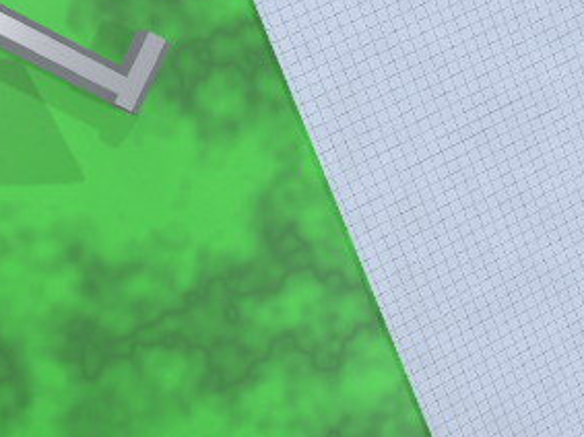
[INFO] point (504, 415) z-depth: 53.1 inches
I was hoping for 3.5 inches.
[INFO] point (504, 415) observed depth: 53.1 inches
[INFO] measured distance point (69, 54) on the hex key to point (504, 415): 52.6 inches
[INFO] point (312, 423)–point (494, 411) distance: 49.7 inches
